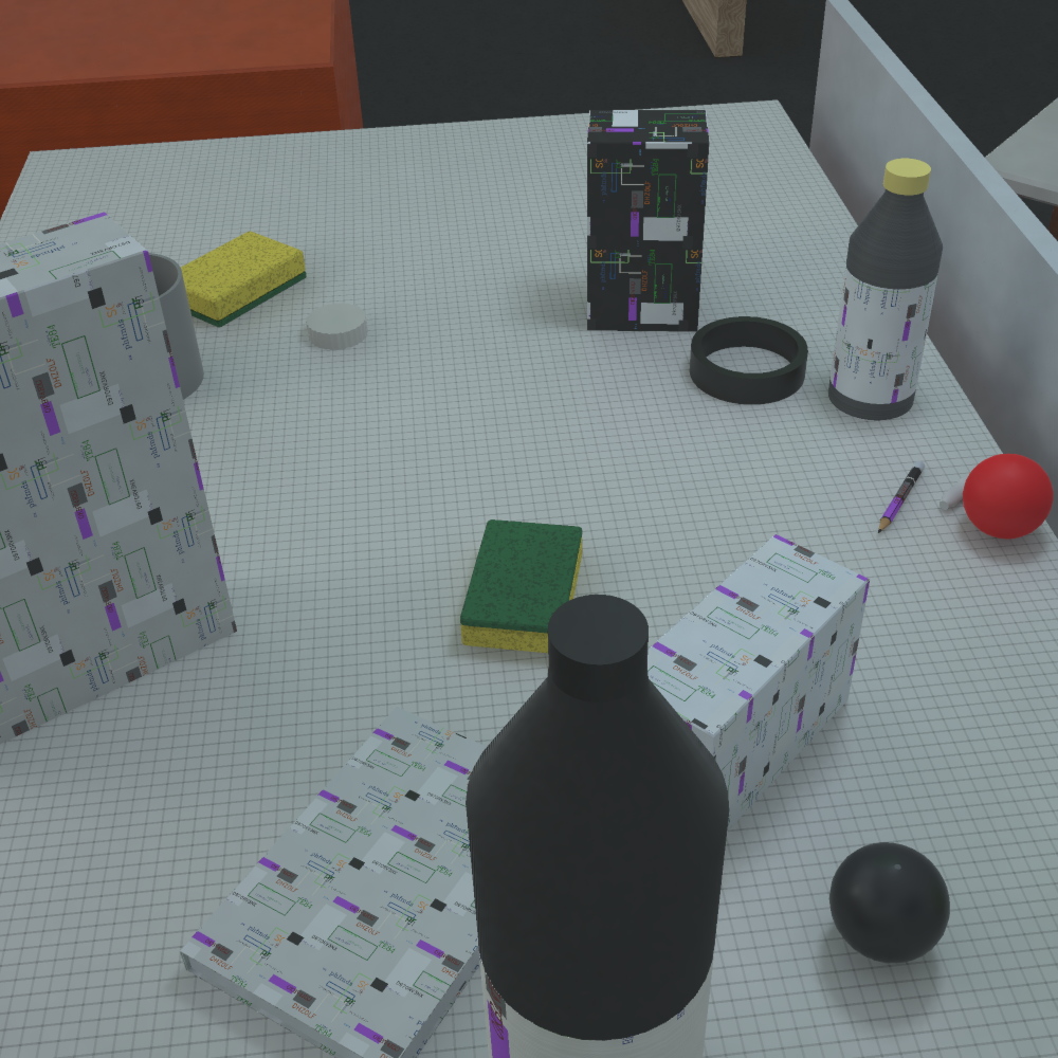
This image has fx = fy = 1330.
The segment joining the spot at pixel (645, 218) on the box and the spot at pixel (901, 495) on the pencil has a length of 0.302 m.
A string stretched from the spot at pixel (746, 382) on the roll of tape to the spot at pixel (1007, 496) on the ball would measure 0.229 m.
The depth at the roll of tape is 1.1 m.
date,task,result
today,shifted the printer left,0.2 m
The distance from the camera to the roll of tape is 1.1 m.
